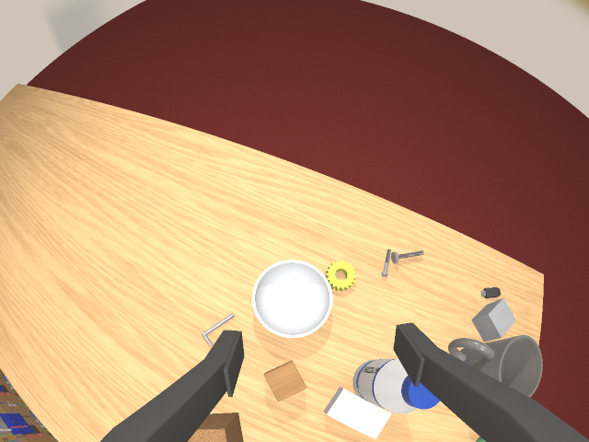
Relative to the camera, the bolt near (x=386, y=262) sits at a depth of 12.8 inches.
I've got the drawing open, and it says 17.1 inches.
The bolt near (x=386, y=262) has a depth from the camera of 17.1 inches.
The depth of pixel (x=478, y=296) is 16.4 inches.
